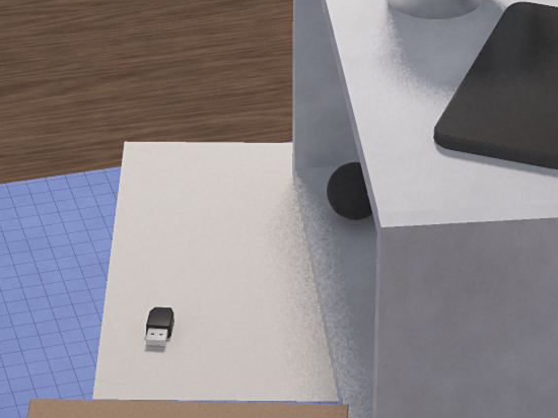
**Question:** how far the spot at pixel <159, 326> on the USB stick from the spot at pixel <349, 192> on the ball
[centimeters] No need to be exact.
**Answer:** roughly 16 centimeters

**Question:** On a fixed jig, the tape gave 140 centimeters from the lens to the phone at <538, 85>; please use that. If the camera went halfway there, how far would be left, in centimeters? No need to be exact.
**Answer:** 70 centimeters

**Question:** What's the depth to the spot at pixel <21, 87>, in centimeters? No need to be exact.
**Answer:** roughly 359 centimeters

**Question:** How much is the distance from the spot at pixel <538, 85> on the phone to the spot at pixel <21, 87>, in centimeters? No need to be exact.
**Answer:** roughly 225 centimeters

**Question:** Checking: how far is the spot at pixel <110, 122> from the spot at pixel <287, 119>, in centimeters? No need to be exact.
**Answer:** roughly 24 centimeters

